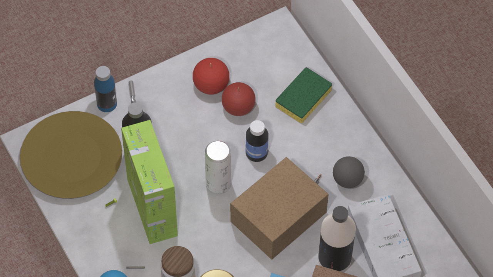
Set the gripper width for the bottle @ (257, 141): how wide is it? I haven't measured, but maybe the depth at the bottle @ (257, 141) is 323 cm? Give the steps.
Depth ≈ 315.3 cm
Edges: (245, 141), (268, 141)
Apparent span = 268 - 245 = 23 px
Focal length ≈ 1520 px
Physical span = depth · apparent span / focal length = 315.3 · 23 / 1520 = 4.8 cm
